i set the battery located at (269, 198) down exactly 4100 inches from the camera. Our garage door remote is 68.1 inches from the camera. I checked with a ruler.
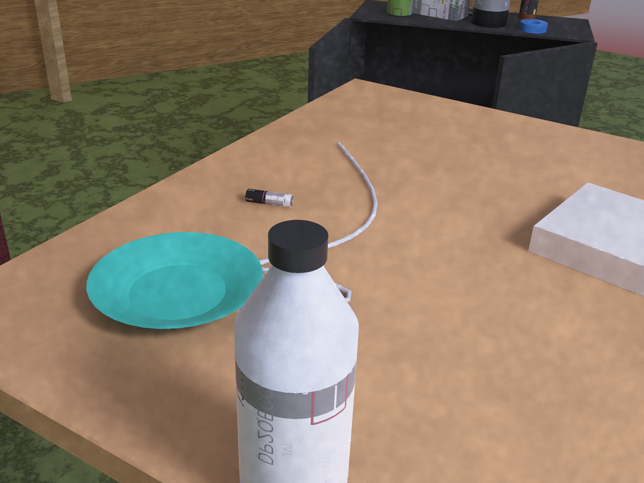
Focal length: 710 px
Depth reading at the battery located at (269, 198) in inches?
That 4100 inches doesn't fit this picture. I'd estimate 29.9 inches.
